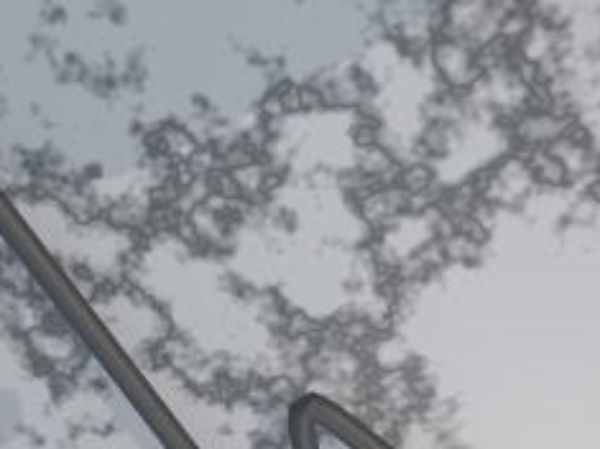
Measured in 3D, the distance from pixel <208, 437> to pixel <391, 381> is 48 mm.
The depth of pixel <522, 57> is 192 mm.
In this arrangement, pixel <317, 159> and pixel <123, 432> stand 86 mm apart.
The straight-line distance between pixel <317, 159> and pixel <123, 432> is 86 mm.
